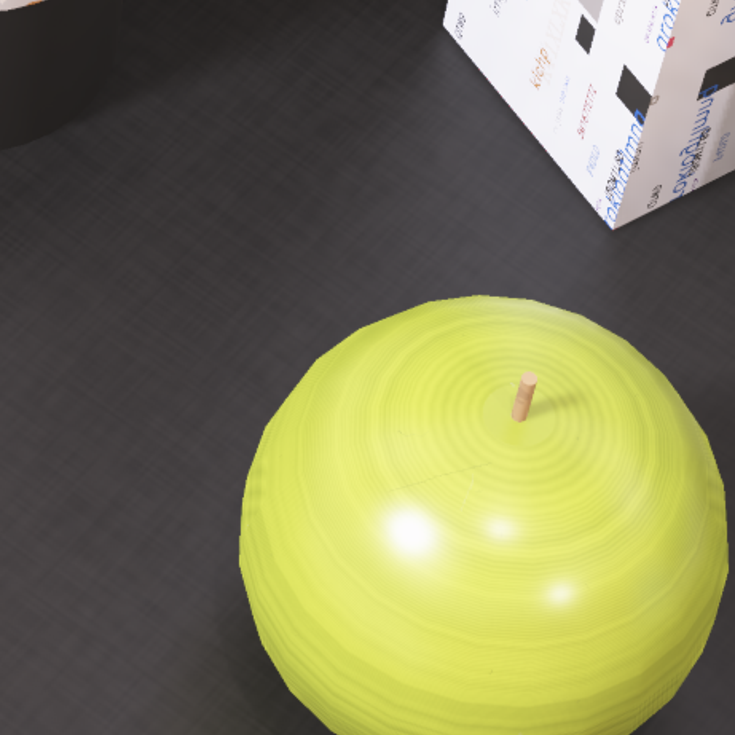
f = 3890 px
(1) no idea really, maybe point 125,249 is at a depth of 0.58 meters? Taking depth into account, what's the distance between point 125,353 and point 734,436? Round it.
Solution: 0.11 meters.
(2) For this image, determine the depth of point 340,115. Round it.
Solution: 0.72 meters.
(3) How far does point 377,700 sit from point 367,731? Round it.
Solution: 0.01 meters.
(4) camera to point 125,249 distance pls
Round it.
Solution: 0.7 meters.
